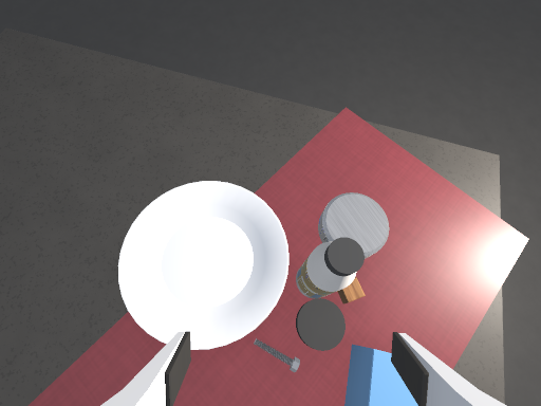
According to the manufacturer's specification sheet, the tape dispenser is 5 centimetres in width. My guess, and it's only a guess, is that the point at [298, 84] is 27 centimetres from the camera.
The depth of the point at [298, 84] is 133 centimetres.
